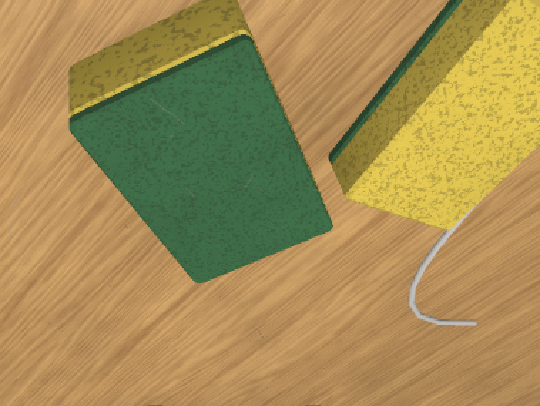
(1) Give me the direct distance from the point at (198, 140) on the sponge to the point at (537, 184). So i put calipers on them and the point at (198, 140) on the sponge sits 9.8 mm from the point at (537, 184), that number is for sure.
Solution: Roughly 224 mm. The 9.8 mm figure must have the wrong number or unit.
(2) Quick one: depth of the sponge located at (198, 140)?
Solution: 225 mm.
